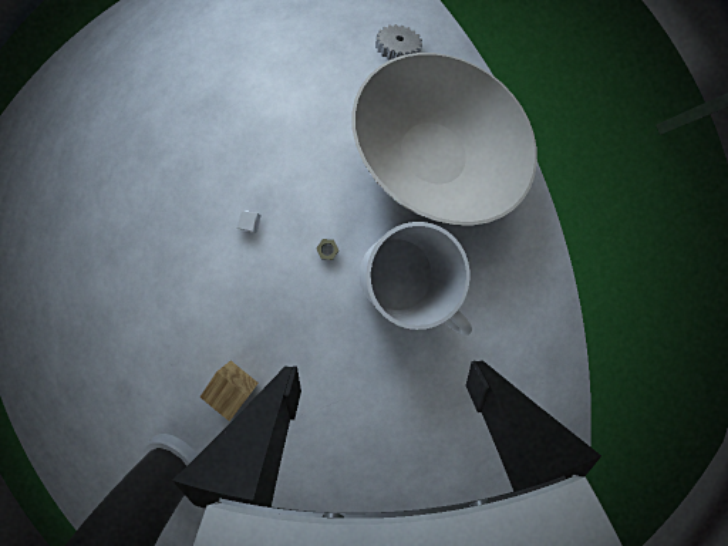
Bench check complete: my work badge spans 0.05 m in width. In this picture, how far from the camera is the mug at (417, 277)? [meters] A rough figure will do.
0.29 m
